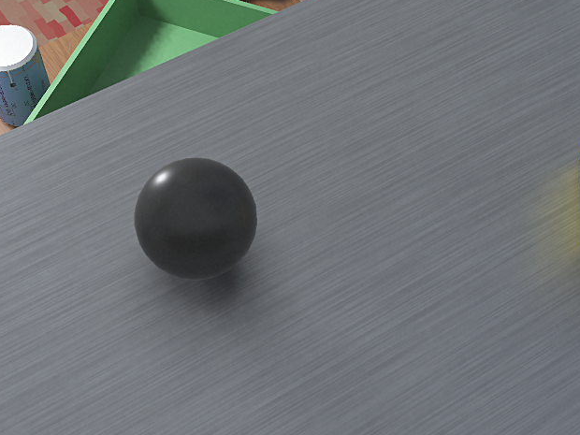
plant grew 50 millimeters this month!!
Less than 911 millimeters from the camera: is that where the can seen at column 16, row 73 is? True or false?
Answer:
False
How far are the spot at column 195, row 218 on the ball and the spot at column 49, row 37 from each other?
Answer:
1846 millimeters
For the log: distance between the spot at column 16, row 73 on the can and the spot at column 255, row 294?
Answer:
756 millimeters
